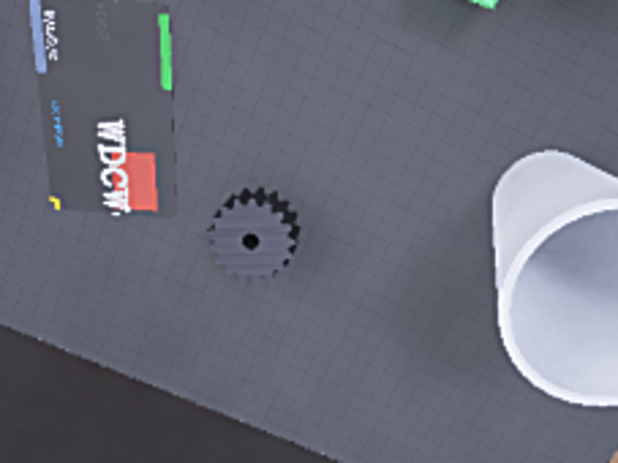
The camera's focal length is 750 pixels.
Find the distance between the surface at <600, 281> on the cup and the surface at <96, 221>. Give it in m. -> 0.21 metres.
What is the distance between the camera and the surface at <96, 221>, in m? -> 0.34 metres.
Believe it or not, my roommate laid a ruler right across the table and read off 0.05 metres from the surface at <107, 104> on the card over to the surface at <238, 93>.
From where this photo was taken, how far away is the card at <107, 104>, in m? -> 0.3 metres.
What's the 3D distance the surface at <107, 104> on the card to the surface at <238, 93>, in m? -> 0.05 metres.
